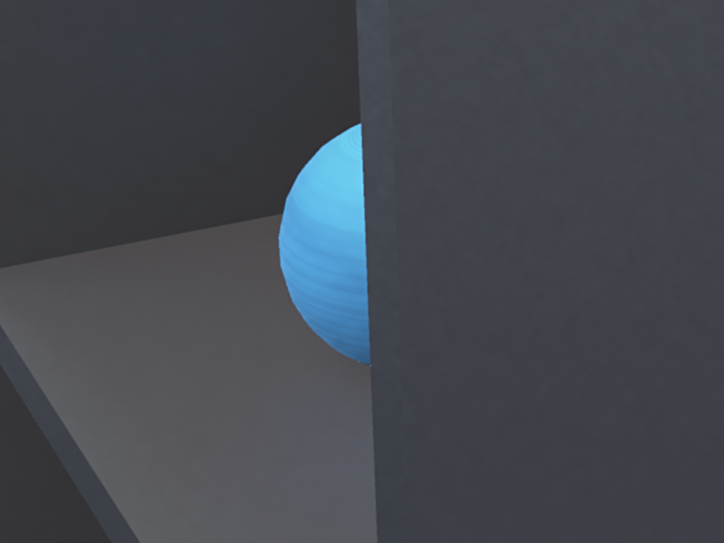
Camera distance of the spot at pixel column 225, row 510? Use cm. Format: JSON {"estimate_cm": 59.3}
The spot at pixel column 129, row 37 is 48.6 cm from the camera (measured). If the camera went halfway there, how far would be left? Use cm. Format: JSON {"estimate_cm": 24.3}
